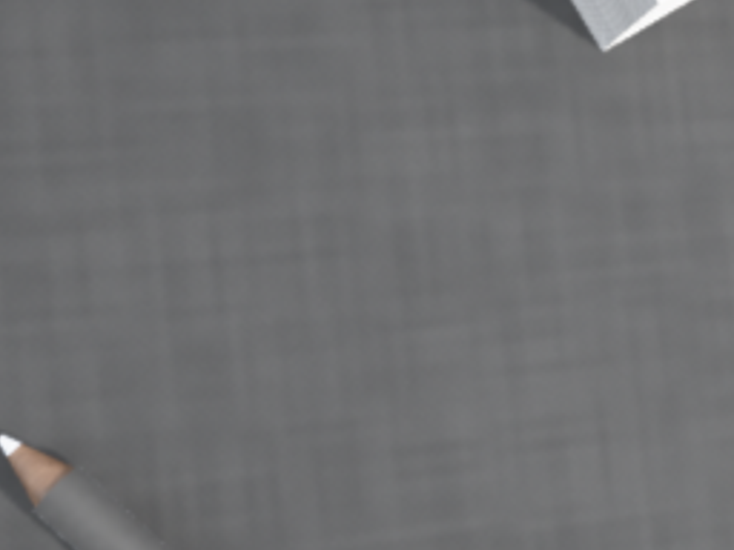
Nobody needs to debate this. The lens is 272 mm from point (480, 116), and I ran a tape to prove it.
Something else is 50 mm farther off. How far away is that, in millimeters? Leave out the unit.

322

